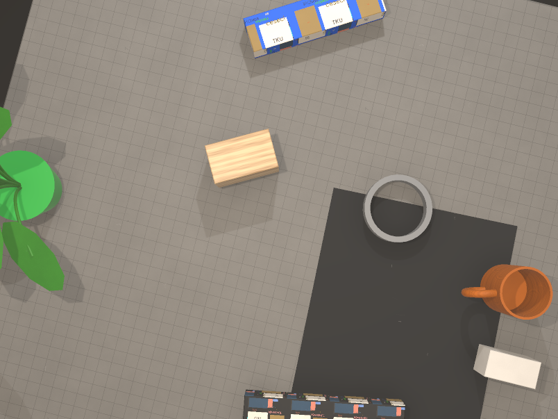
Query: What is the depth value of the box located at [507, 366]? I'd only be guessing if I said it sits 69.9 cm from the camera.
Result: Its depth is about 99.9 cm.
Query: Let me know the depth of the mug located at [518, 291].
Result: Depth: 105.7 cm.
